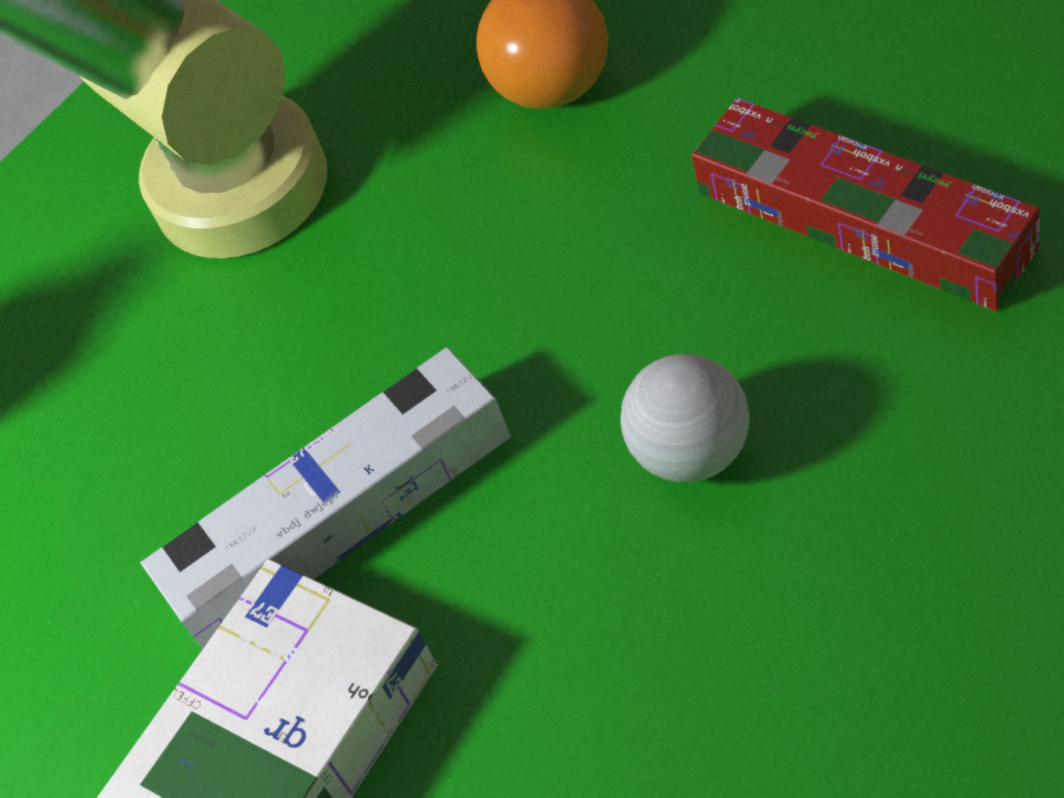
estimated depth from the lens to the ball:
912 mm
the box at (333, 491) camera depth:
955 mm
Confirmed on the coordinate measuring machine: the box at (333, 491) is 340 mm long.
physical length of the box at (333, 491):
340 mm
